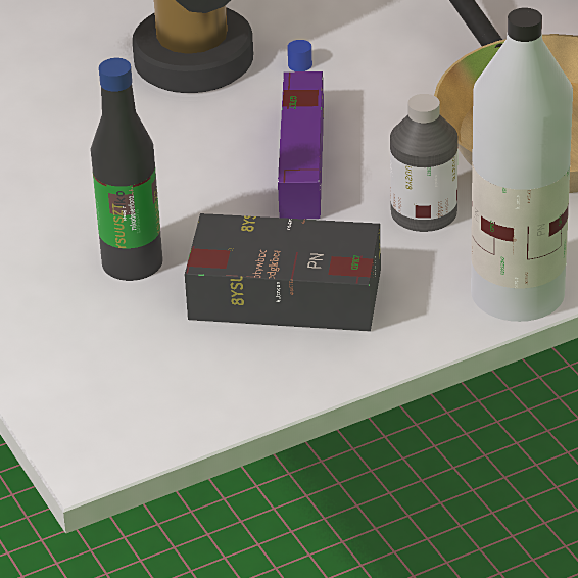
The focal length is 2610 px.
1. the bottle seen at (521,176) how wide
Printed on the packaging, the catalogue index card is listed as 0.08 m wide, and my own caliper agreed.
0.09 m.
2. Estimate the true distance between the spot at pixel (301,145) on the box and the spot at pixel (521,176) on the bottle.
0.32 m.
